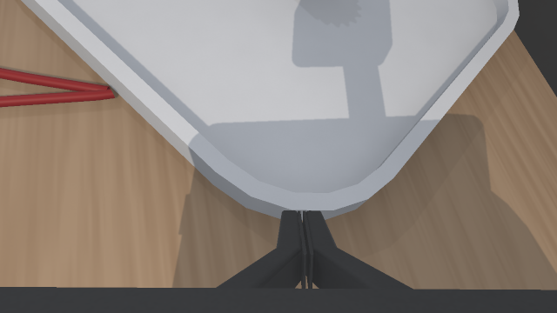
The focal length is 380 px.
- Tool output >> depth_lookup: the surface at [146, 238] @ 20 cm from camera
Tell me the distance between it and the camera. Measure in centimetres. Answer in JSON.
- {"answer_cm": 20}
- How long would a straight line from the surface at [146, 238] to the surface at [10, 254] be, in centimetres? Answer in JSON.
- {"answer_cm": 6.3}
